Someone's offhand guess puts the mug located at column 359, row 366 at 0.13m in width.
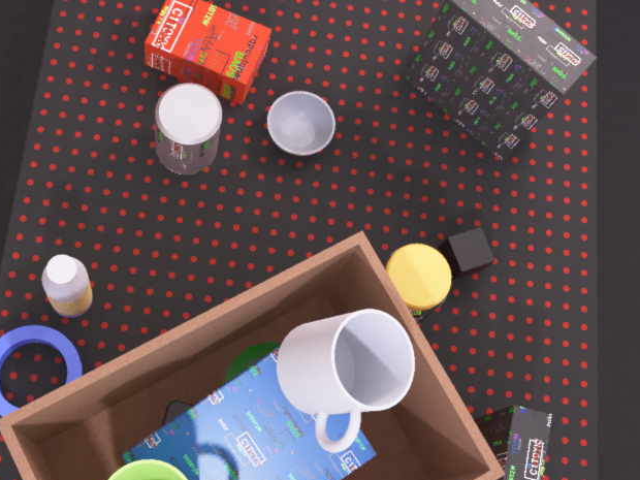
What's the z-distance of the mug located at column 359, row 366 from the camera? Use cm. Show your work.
True size ≈ 12.5 cm
Edge pixels: (295, 406), (403, 329)
Apparent size = √((403 - 295)² + (406 - 329)²) = 133 px
Focal length ≈ 1040 px
Depth = focal length · true size / apparent size = 1040 · 12.5 / 133 = 97.7 cm
